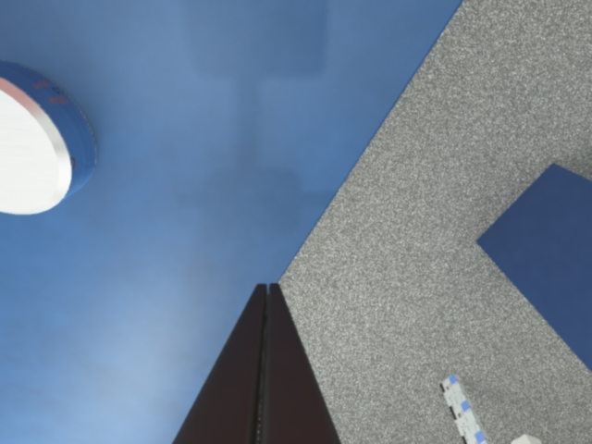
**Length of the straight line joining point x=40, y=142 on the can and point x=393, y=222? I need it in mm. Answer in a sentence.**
Taking depth into account, point x=40, y=142 on the can and point x=393, y=222 are 1129 mm apart.

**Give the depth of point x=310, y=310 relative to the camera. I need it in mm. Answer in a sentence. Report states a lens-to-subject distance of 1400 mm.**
Seen from the camera, point x=310, y=310 lies at a depth of 1400 mm.

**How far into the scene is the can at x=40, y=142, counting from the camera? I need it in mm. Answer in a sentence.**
The distance from the camera to the can at x=40, y=142 is 170 mm.

